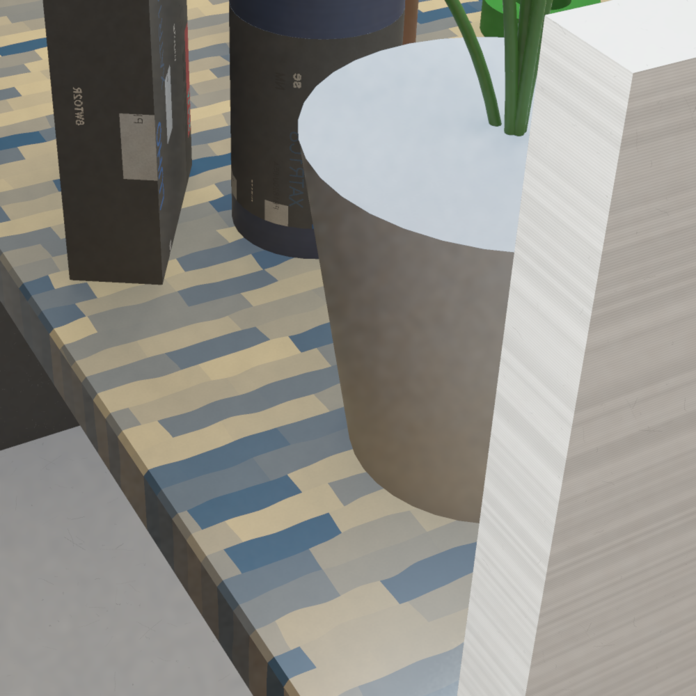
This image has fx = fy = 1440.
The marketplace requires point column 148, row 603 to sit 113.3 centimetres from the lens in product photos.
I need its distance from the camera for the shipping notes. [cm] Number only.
137.9

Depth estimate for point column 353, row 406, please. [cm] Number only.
48.4

